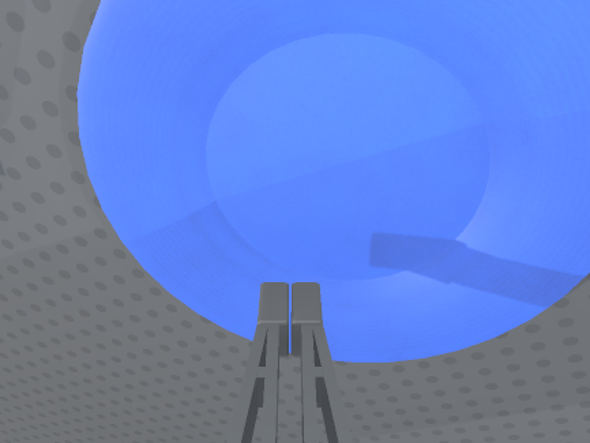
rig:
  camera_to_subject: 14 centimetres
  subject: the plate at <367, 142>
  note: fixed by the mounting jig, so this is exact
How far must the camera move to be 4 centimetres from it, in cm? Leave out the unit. 10
